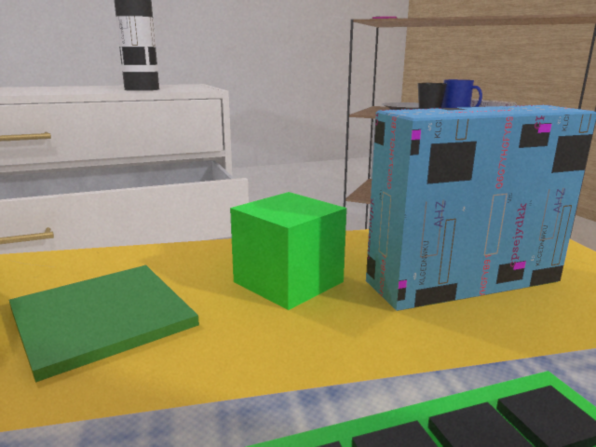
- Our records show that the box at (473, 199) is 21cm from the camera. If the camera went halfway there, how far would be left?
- 10.5cm
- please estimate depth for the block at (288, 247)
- 20.7cm
